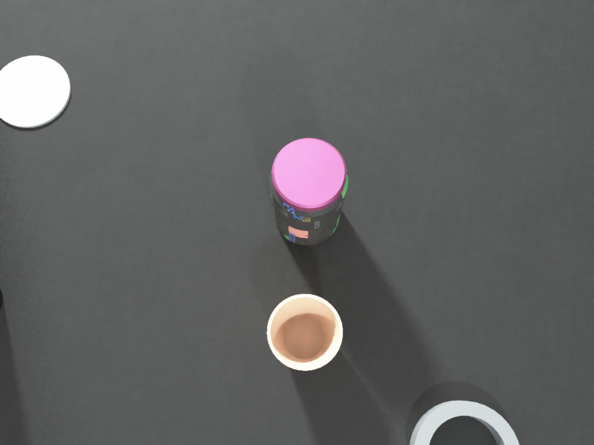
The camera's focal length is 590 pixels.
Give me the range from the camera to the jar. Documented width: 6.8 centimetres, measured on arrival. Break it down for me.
True span ≈ 6.8 cm (from the question)
Edges: (271, 191), (346, 191)
Span in the image = 346 - 271 = 75 px
Depth = focal length × true span / span in the image = 590 × 6.8 / 75 = 53.5 cm
